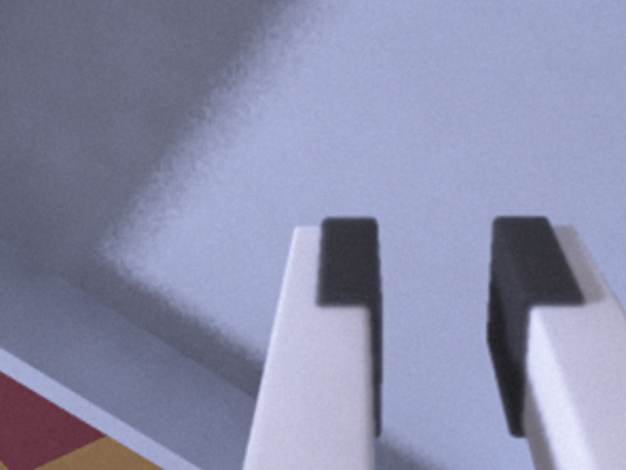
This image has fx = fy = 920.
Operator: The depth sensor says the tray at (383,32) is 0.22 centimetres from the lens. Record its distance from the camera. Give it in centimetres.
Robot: 0.22 centimetres can't be right. It looks like about 15.4 centimetres.
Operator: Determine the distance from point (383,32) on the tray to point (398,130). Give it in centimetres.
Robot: around 1.8 centimetres
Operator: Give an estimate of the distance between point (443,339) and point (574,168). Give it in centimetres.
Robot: around 4.3 centimetres
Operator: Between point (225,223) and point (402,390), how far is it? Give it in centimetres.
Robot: around 5 centimetres
